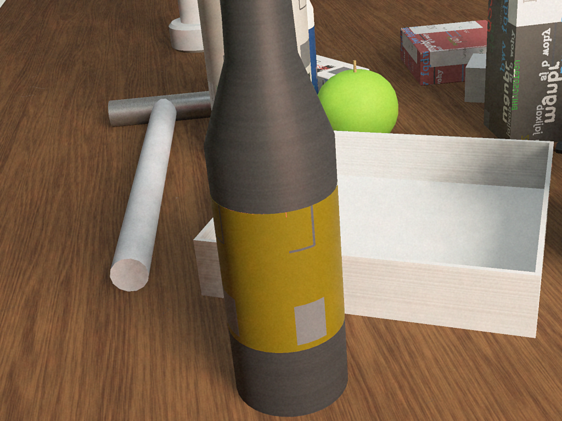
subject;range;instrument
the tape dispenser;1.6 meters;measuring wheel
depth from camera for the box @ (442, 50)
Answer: 0.812 meters.
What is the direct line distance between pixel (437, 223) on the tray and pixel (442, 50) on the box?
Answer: 0.323 meters.
